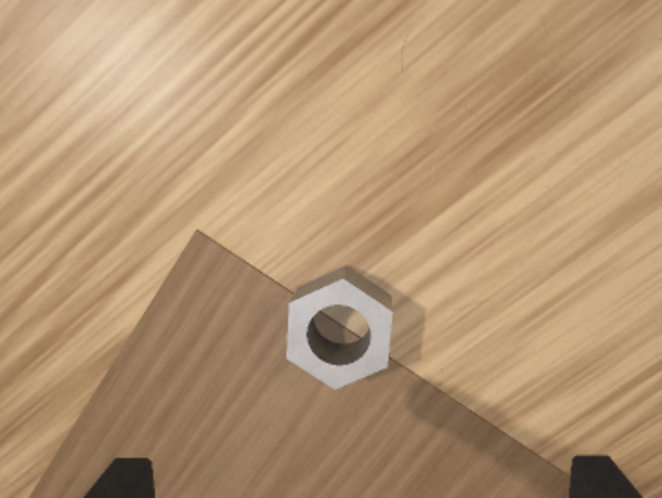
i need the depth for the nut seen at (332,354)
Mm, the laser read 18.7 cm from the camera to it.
18.7 cm from the camera.
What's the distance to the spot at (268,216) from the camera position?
That's 19.1 cm.
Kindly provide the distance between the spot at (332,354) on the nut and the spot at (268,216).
Straight line: 5.7 cm.
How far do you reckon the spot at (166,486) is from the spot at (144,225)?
I get 11.3 cm.
